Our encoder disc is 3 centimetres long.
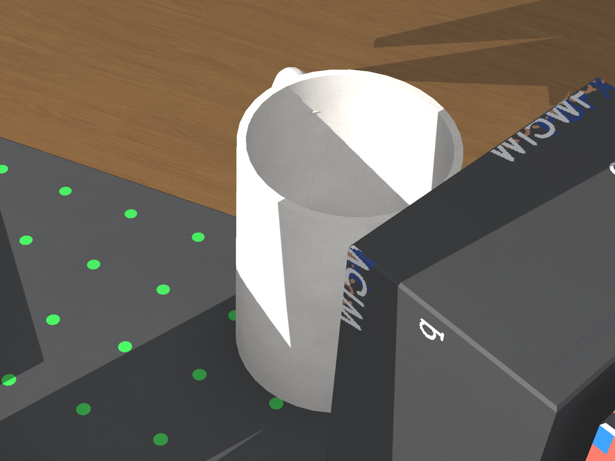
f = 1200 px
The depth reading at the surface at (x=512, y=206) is 29.2 centimetres.
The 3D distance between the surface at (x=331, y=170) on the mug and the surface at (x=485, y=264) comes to 18 centimetres.
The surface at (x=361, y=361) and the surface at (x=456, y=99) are 140.3 centimetres apart.
